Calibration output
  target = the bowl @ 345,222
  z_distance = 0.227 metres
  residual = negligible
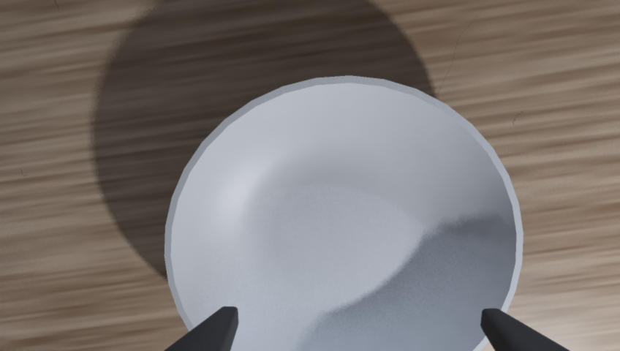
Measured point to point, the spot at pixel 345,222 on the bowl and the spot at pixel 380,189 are 0.026 metres apart.
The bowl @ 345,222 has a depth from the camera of 0.227 metres.
